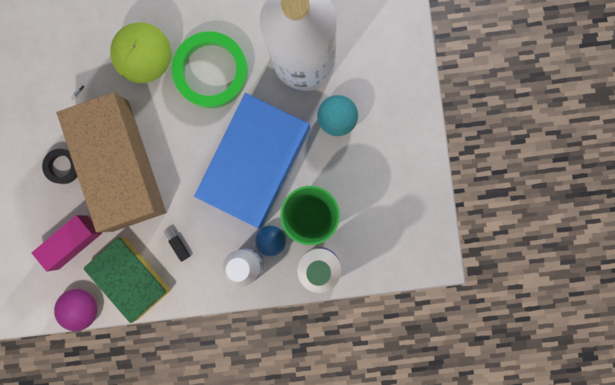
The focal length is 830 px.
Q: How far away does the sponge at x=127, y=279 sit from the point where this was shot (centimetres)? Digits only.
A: 114.1
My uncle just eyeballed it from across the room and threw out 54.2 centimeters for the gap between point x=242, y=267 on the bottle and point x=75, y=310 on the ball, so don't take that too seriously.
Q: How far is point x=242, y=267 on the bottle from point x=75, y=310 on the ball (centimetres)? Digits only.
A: 24.7
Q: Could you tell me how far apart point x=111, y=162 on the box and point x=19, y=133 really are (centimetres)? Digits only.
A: 18.3
